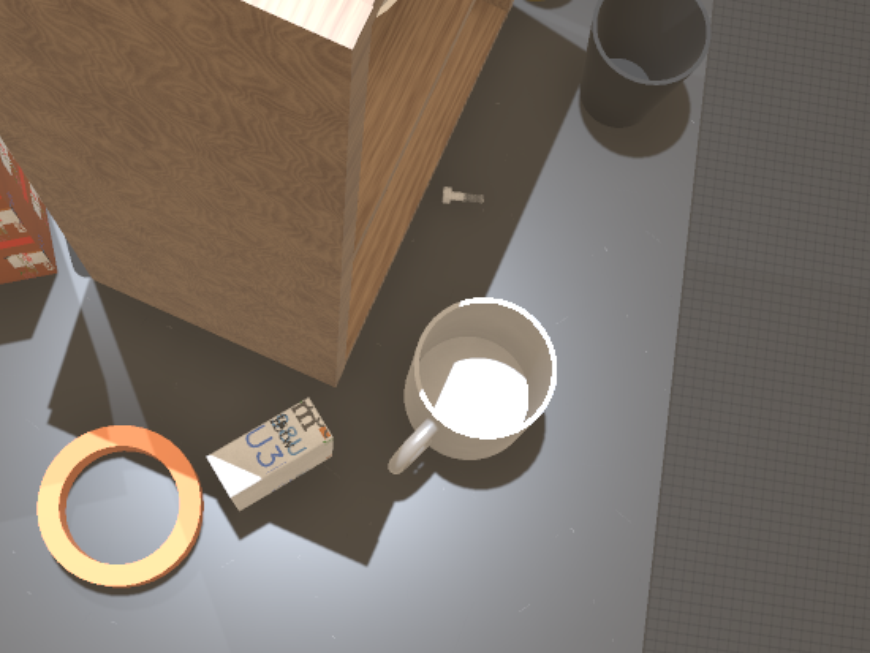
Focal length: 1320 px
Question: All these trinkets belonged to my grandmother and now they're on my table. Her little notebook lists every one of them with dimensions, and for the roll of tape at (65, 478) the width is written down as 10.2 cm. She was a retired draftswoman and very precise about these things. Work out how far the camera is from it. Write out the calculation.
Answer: Physical size = 10.2 cm (given)
Edges: (46, 544), (193, 470)
Apparent size = √((193 − 46)² + (544 − 470)²) = 165 px
Distance from the camera = focal length × physical size ÷ apparent size = 1320 × 10.2 ÷ 165 = 81.6 cm
